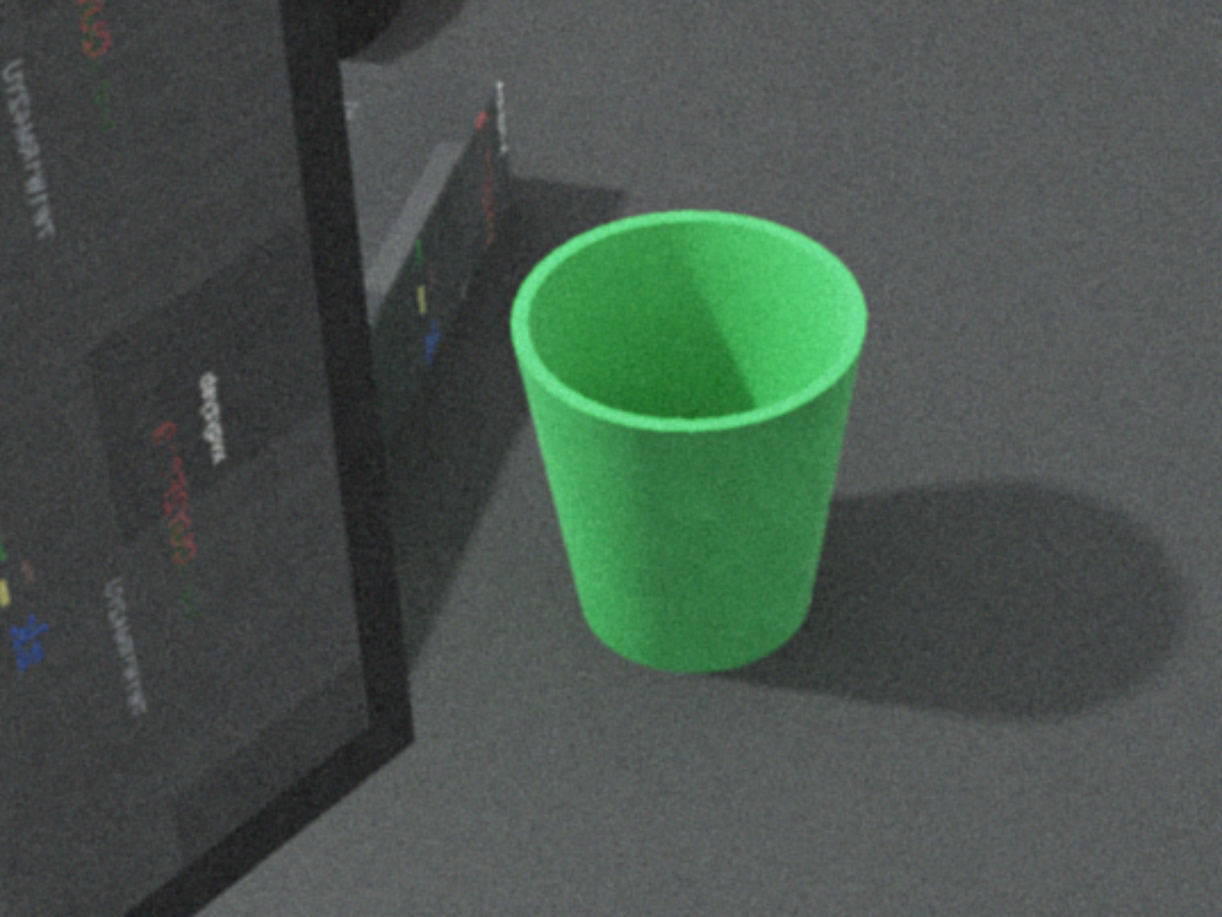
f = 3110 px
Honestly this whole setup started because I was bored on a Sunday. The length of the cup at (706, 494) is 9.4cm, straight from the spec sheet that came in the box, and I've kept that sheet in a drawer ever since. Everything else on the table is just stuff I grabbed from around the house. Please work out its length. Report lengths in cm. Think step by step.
Actual size = 9.4 cm (your figure)
Answer: 9.4 cm
